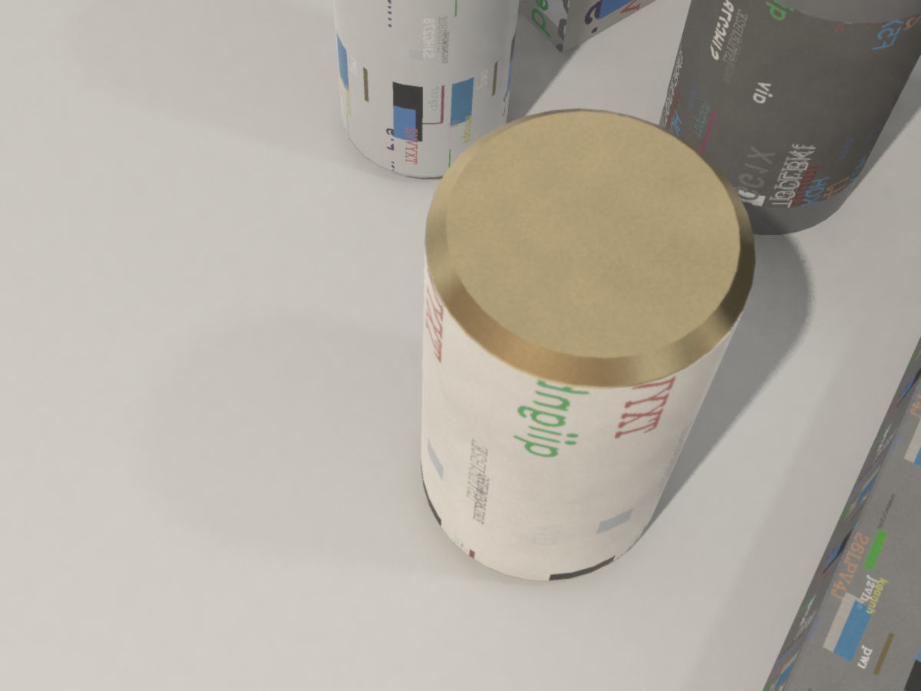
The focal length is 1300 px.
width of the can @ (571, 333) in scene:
6 cm.
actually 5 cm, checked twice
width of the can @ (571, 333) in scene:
5 cm.
